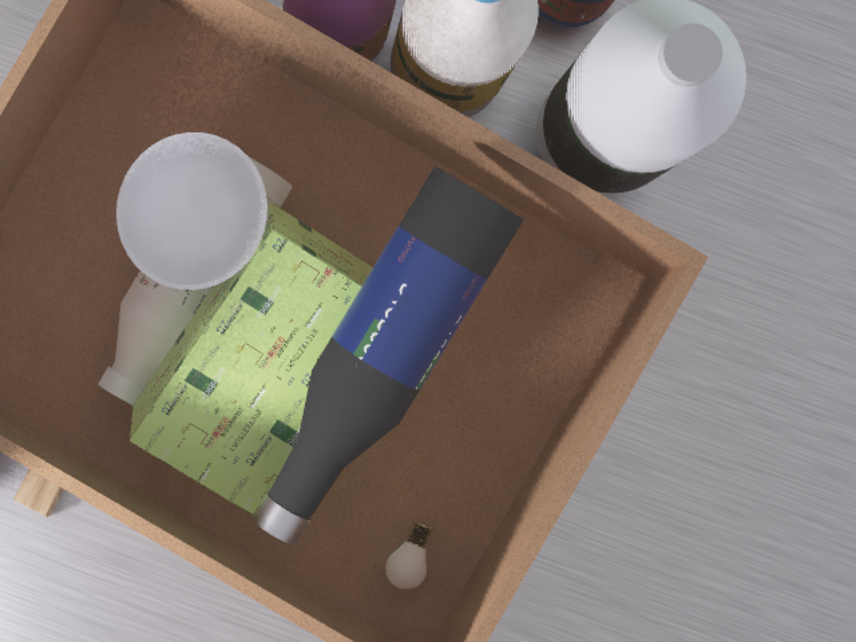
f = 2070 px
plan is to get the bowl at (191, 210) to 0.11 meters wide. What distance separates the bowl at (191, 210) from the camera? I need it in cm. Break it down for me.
Real size ≈ 9.2 cm
Opposite edges: (117, 211), (266, 211)
Size in pixels = 266 - 117 = 149 px
Depth = focal length × real size / size in pixels = 2070 × 9.2 / 149 = 127.8 cm
